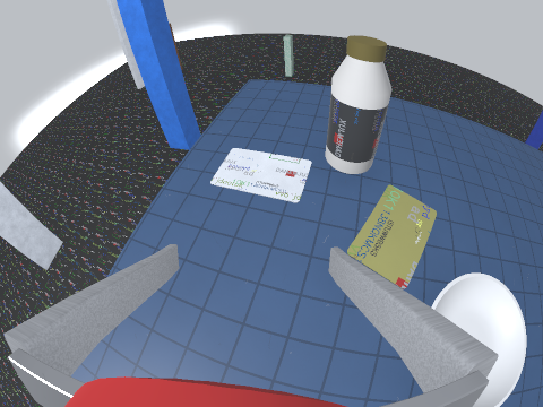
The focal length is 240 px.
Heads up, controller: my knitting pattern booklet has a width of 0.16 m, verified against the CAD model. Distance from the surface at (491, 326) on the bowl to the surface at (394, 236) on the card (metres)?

0.115 m

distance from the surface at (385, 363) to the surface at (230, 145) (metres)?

0.246 m

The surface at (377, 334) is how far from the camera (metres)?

0.133 m

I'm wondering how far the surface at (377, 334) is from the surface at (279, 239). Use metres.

0.1 m

